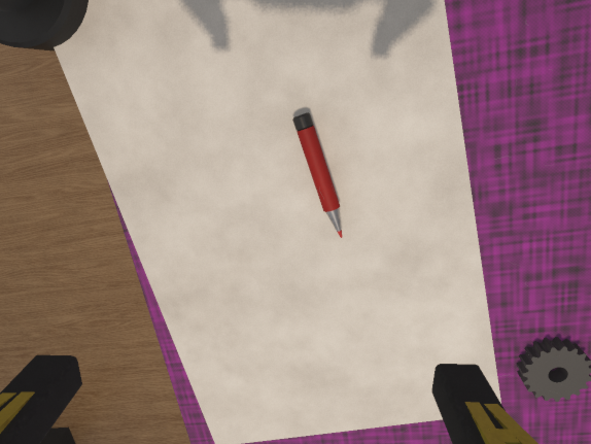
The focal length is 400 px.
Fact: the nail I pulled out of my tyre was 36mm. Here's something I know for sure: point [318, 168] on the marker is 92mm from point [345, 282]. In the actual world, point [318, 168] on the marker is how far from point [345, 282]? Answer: 92mm
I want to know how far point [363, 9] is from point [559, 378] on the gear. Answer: ~295mm
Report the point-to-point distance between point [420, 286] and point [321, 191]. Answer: ~105mm
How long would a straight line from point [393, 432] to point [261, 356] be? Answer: ~131mm
